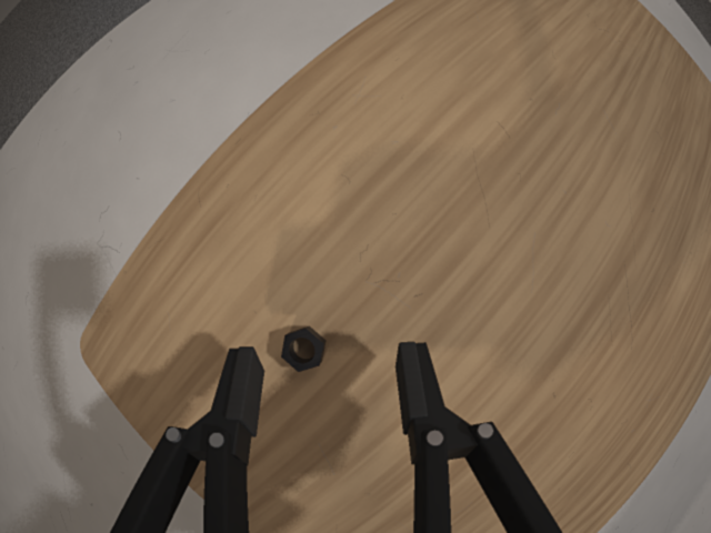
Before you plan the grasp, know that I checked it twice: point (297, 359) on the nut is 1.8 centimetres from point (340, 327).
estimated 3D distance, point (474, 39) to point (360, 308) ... 12.3 centimetres
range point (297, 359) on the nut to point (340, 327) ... 1.8 centimetres
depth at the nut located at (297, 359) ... 10.5 centimetres
